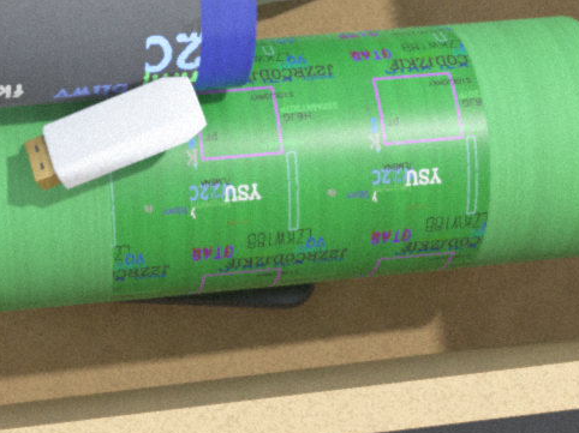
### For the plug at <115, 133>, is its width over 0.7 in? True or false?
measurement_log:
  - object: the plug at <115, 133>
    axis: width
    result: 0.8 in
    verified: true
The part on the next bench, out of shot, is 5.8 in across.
True

